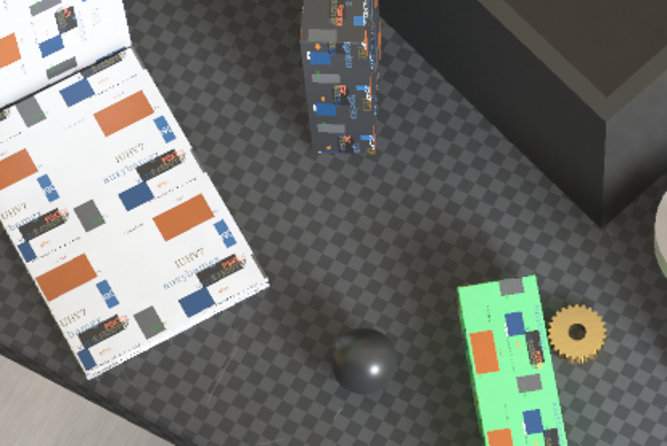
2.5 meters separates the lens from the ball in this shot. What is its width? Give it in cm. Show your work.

Depth = 250.0 cm (given)
Endpoints: (331, 360), (396, 360)
Size in the image = 396 - 331 = 65 px
Focal length ≈ 3920 px
Real size = depth × size in the image / focal length = 250.0 × 65 / 3920 = 4.1 cm
